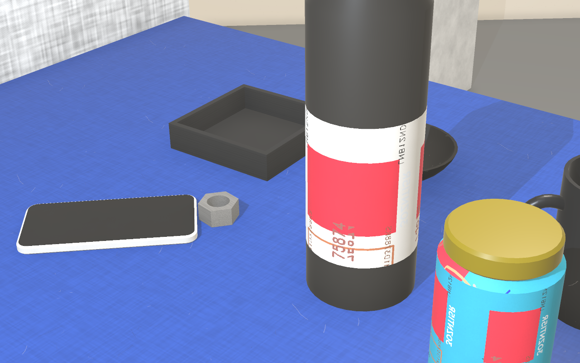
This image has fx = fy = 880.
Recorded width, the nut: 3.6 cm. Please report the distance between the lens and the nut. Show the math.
Real span = 3.6 cm (your figure)
Edges: (198, 211), (238, 207)
Span in the image = sqrt((238 - 198)**2 + (211 - 207)**2) = 40 px
Distance from the camera = focal length * real span / span in the image = 880 * 3.6 / 40 = 79.2 cm
